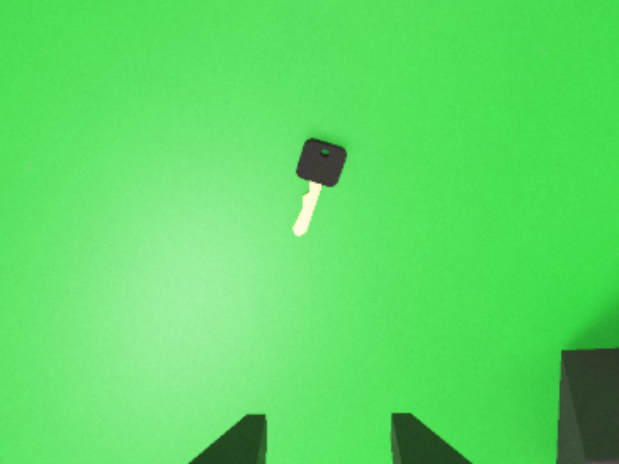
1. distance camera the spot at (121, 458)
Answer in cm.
about 47.6 centimetres
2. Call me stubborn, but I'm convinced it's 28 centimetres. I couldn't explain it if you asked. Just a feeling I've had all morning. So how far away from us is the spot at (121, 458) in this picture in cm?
about 47.6 centimetres
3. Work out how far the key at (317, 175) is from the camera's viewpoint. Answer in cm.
about 34.7 centimetres
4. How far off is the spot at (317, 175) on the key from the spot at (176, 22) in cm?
about 8.6 centimetres
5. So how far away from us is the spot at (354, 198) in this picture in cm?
about 35.6 centimetres
